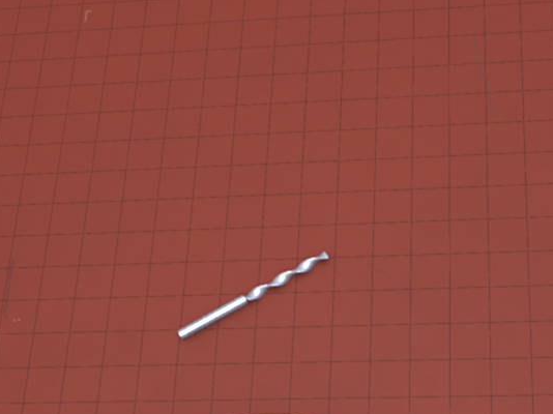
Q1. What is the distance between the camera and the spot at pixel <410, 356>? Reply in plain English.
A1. Relative to the camera, the spot at pixel <410, 356> sits at a depth of 17.1 inches.

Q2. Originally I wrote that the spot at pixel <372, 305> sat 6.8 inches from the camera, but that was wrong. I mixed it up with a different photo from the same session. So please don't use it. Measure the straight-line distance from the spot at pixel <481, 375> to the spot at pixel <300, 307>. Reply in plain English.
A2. Straight-line distance, the spot at pixel <481, 375> to the spot at pixel <300, 307>: 2.4 inches.

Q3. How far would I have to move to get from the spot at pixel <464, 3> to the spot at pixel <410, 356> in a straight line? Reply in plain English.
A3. Taking depth into account, the spot at pixel <464, 3> and the spot at pixel <410, 356> are 5.2 inches apart.

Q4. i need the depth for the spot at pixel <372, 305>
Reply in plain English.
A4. The camera sees the spot at pixel <372, 305> at a depth of 17.6 inches.

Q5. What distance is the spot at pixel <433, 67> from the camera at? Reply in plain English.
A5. The z-distance from the camera to the spot at pixel <433, 67> is 19.2 inches.

